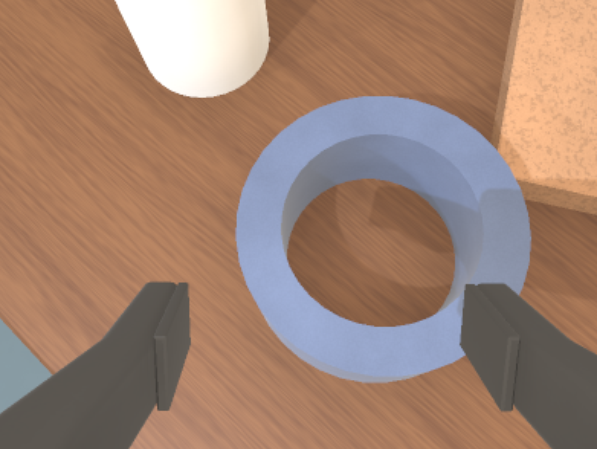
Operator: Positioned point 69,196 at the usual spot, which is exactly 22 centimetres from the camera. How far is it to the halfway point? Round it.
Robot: 11 centimetres
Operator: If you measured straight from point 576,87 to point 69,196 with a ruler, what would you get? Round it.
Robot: about 19 centimetres
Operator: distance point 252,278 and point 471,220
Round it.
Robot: about 7 centimetres
